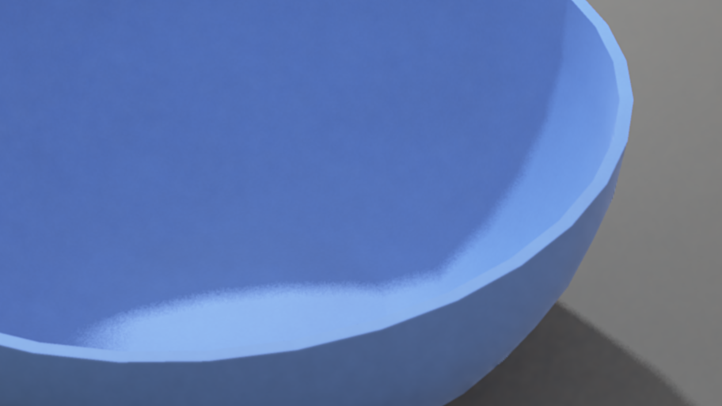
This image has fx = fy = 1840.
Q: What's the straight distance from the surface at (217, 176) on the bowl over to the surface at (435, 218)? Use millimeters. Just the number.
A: 64
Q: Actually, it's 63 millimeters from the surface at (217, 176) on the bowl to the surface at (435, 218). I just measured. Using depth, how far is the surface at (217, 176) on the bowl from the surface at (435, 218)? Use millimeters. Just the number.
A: 63
